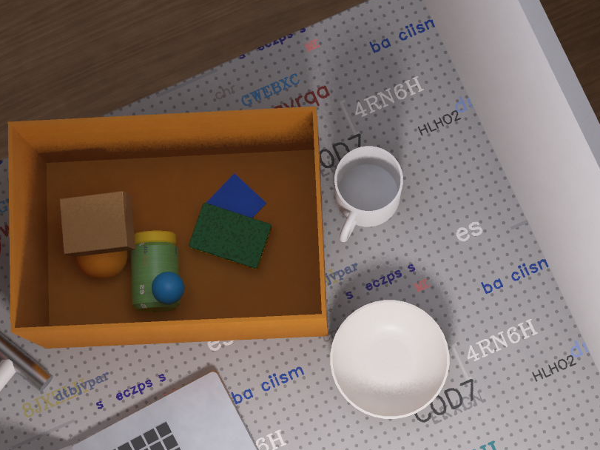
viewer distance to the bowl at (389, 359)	201 cm
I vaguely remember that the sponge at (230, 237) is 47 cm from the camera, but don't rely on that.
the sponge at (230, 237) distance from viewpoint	201 cm
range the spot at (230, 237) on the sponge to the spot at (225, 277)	6 cm
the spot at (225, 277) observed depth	203 cm
